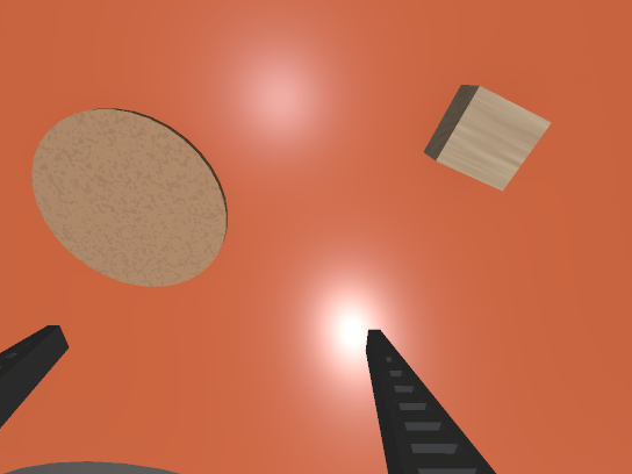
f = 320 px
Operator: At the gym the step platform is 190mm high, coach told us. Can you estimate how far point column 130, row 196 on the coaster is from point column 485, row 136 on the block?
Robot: approx. 173mm
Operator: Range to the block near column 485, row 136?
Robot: approx. 143mm
